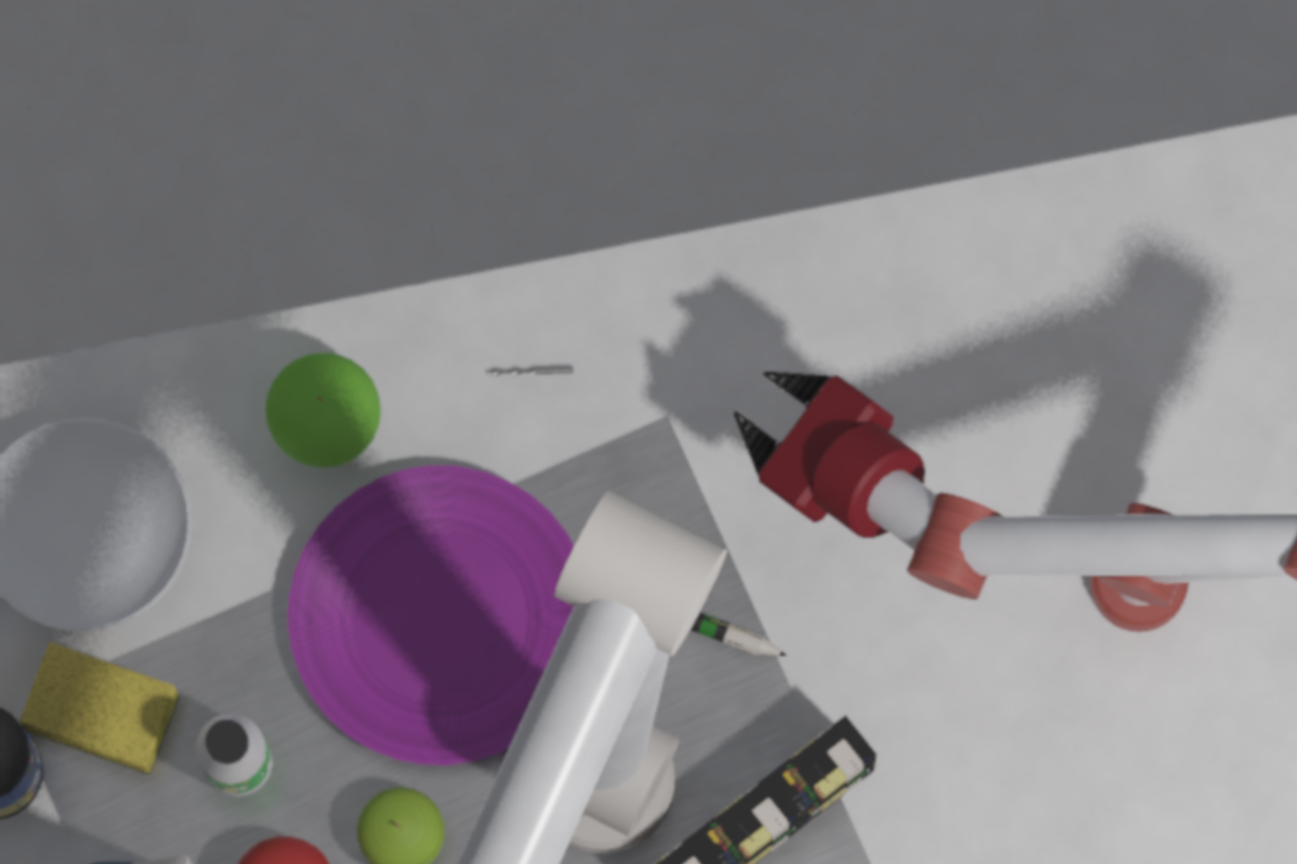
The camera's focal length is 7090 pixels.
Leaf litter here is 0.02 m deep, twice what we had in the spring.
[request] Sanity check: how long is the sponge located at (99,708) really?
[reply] 0.1 m end to end.
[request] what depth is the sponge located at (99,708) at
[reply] I'd estimate 5.02 m.
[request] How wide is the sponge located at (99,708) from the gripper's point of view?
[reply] It's about 0.06 m across.
